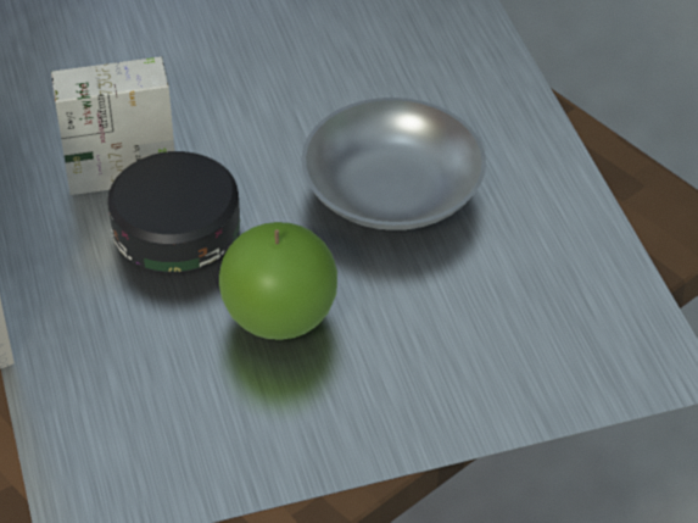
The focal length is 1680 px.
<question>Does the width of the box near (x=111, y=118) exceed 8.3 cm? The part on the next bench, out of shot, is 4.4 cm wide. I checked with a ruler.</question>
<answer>no</answer>
